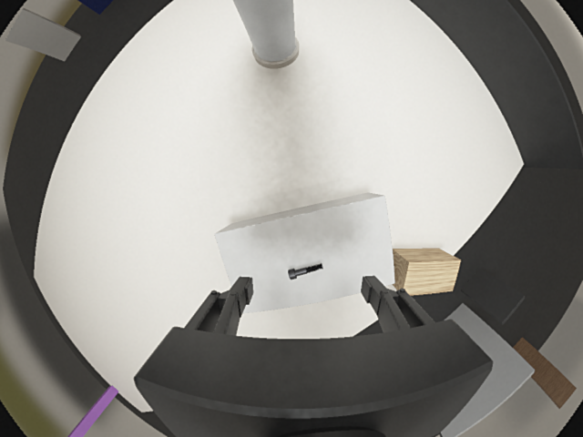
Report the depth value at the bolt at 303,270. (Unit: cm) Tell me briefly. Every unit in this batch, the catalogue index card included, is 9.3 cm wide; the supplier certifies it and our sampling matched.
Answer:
It's about 29.2 cm away.
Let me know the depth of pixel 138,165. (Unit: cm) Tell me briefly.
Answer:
It's roughly 37.8 cm from the lens.
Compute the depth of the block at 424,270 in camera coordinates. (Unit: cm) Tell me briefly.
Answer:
Approximately 30.4 cm.
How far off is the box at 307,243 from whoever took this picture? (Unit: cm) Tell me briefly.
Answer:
Around 29.8 cm.
